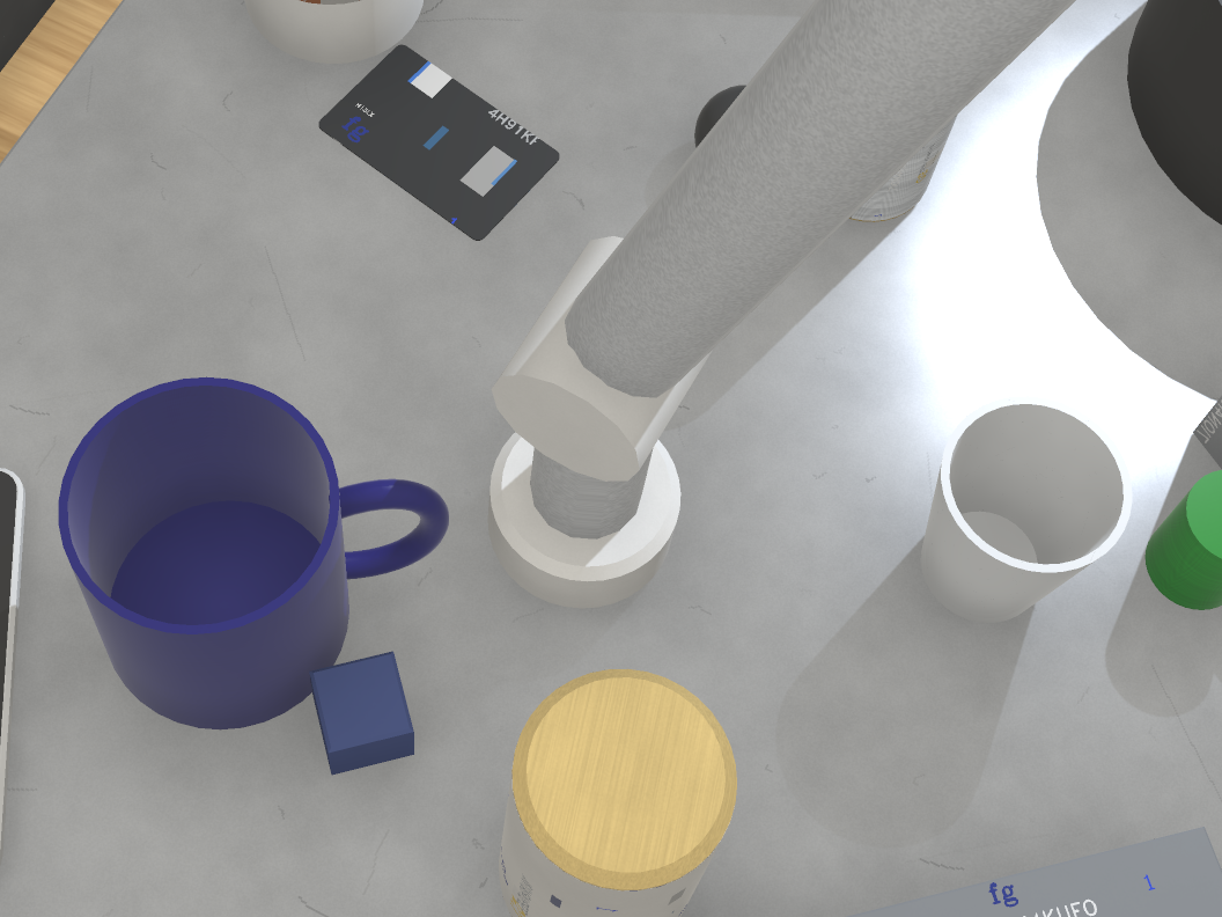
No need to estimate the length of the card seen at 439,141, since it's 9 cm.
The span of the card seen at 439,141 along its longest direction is 9 cm.
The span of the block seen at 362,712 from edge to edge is 3 cm.
